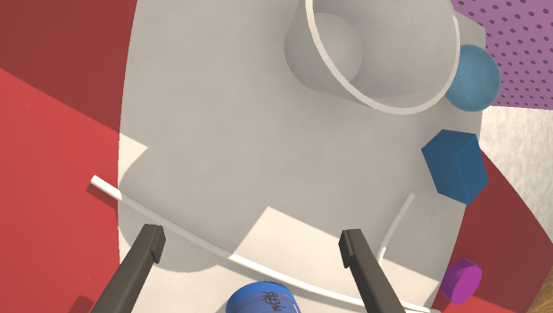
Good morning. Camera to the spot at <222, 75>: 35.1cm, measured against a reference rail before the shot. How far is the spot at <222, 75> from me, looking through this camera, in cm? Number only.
35.1

